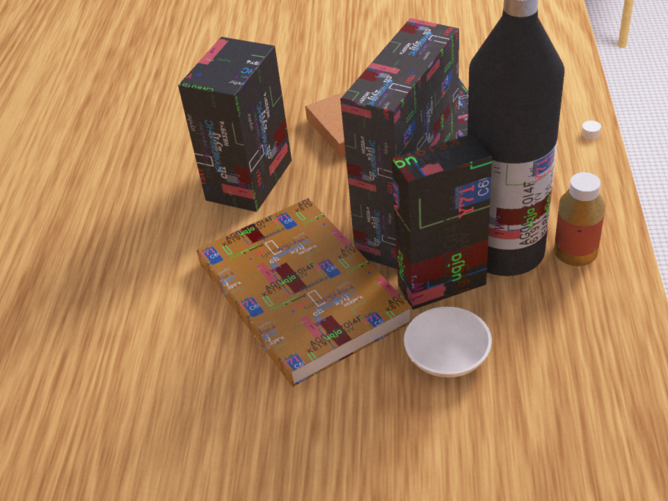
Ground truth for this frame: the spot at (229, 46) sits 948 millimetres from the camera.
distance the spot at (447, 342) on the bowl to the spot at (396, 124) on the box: 202 millimetres.
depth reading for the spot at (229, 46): 948 millimetres.
